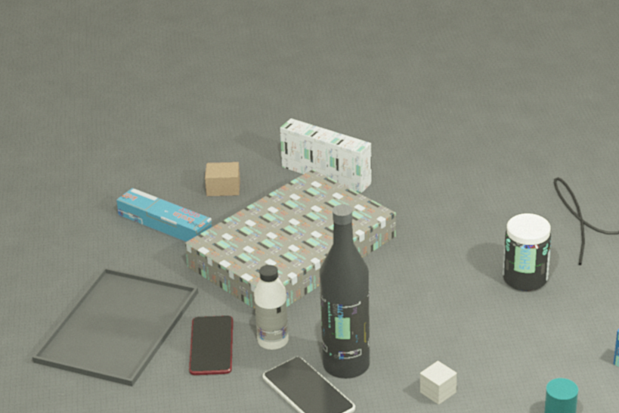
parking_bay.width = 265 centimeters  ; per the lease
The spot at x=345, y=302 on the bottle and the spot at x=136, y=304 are 43 centimeters apart.
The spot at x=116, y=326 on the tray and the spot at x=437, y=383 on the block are 56 centimeters apart.
